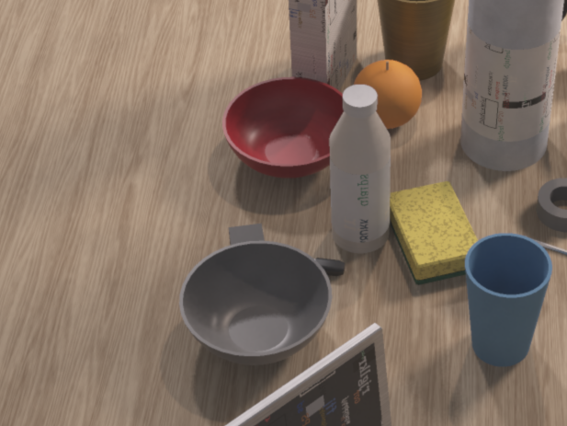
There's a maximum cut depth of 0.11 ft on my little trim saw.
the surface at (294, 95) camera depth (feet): 5
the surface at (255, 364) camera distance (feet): 4
